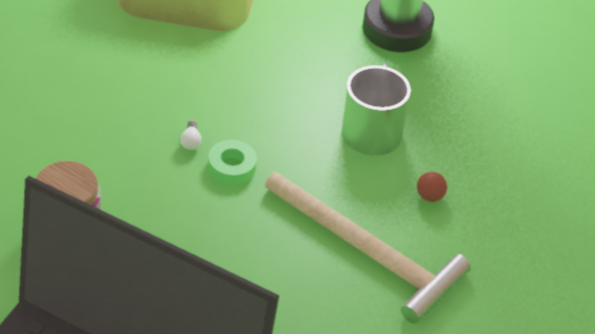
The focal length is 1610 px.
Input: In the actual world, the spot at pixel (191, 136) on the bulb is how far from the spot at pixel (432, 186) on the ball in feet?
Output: 1.1 feet
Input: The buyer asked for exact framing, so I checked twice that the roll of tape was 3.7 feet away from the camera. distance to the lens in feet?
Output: 3.7 feet
